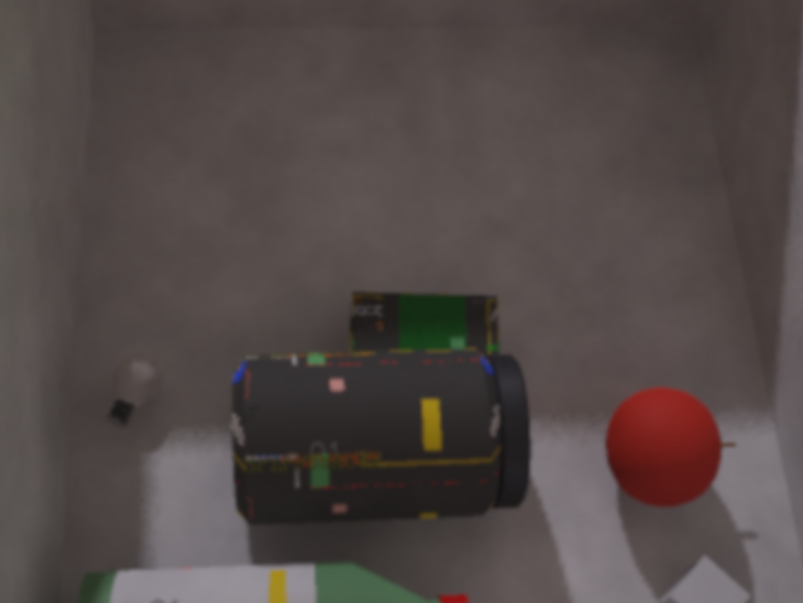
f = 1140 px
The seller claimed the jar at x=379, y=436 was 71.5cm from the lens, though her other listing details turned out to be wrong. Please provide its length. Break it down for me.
Depth ≈ 53.7 cm
Opposite edges: (234, 440), (529, 431)
Size in the image = sqrt((529 - 234)^2 + (440 - 431)^2) = 295 px
Real size = depth * size in the image / focal length = 53.7 * 295 / 1140 = 13.9 cm
